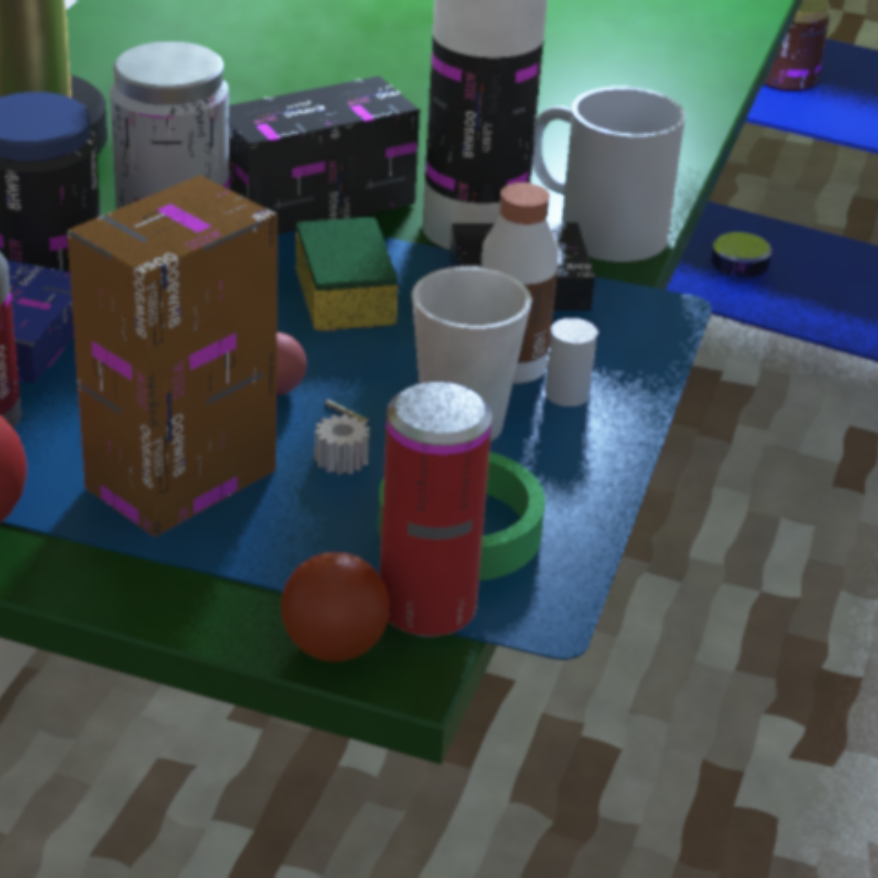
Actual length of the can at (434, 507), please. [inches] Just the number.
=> 5.5
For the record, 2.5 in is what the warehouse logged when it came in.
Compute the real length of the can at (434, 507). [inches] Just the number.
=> 2.5
